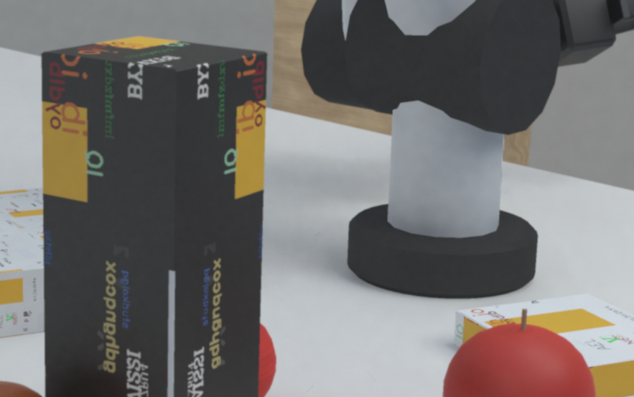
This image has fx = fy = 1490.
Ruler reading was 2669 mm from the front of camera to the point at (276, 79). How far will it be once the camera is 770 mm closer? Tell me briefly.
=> That would be 1899 mm.
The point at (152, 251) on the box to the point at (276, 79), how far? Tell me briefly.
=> It comes to 2056 mm.
